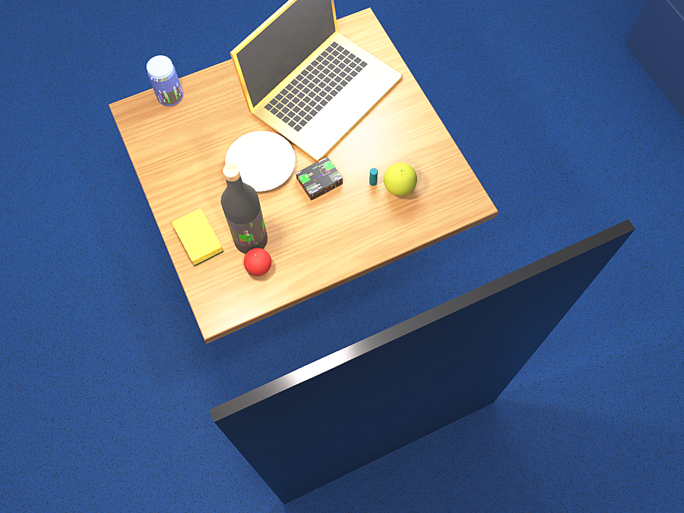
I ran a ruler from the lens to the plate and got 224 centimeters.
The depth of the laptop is 235 centimeters.
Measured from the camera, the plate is 224 centimeters away.
